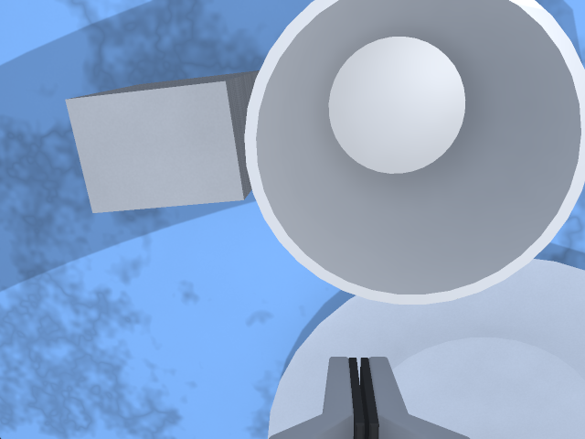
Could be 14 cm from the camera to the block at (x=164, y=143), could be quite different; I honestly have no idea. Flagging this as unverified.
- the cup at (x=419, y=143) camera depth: 22 cm.
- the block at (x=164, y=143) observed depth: 18 cm.
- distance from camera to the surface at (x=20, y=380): 29 cm.
